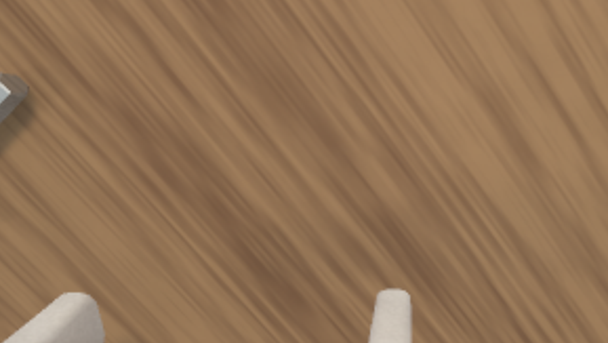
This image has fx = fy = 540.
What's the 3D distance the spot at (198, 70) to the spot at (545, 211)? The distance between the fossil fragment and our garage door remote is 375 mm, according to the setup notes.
Measured point to point, the spot at (198, 70) and the spot at (545, 211) are 81 mm apart.

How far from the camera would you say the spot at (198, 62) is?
The distance between the lens and the spot at (198, 62) is 119 mm.

